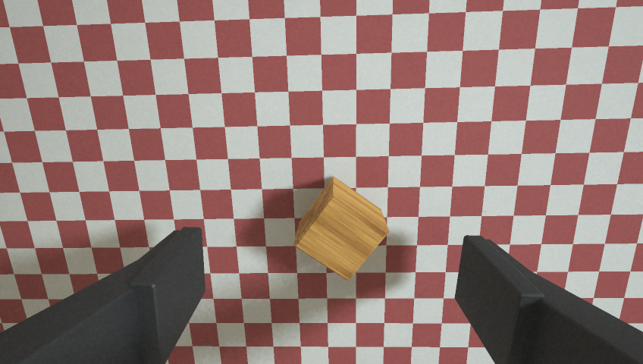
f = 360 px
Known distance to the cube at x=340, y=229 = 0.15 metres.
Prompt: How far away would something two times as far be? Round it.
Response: 0.3 metres

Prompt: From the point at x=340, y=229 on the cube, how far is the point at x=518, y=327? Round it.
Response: 0.07 metres

